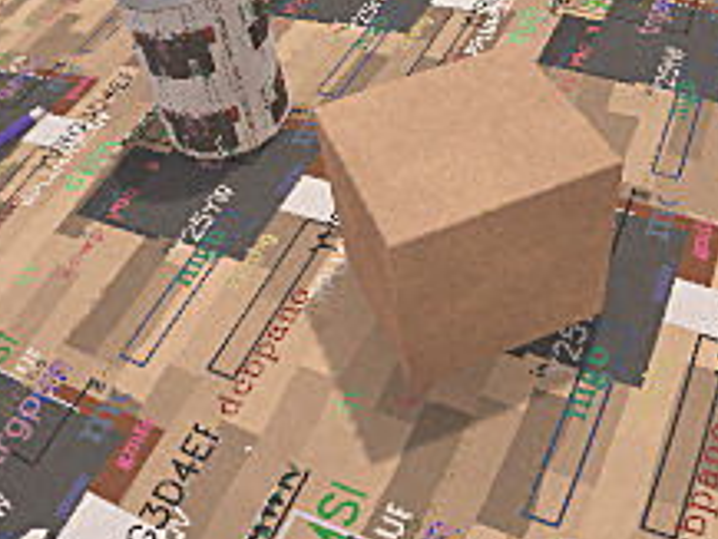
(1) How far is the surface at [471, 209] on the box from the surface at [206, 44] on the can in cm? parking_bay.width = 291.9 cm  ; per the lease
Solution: 18.7 cm
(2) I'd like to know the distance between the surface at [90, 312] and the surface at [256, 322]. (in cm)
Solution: 9 cm
